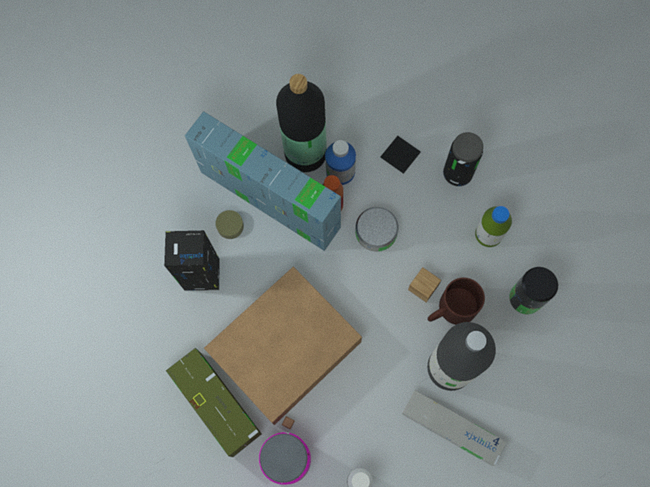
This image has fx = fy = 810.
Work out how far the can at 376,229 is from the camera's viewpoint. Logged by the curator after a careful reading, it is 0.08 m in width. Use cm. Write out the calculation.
Actual size = 8.0 cm (as stated)
Edge pixels: (355, 229), (398, 229)
Size in the image = 398 − 355 = 43 px
Depth = focal length × actual size ÷ size in the image = 810 × 8.0 ÷ 43 = 150.7 cm
